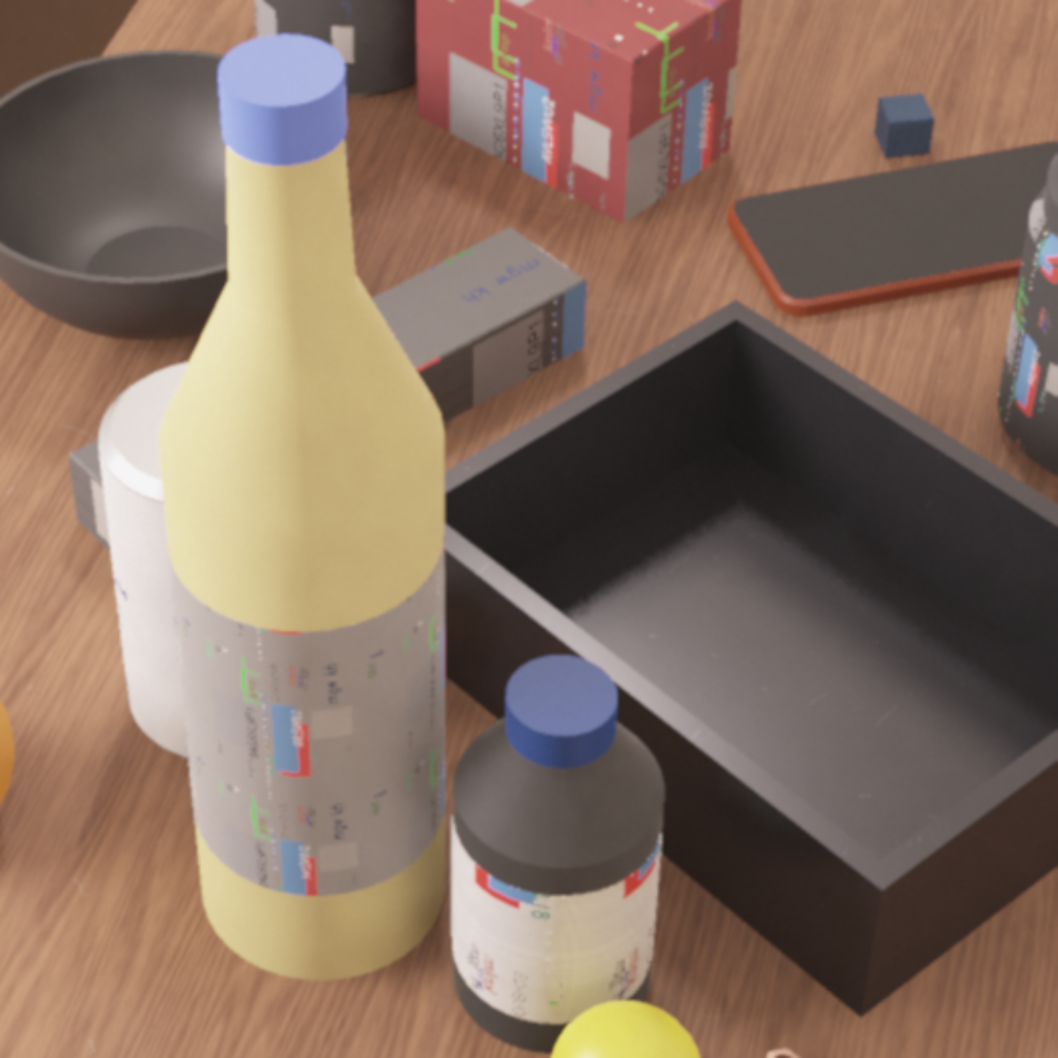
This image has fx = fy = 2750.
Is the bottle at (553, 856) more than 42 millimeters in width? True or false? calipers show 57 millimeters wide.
true
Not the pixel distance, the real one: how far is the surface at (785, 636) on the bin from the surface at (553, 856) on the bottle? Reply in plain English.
I get 206 millimeters.
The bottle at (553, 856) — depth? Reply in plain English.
The camera is 753 millimeters from the bottle at (553, 856).
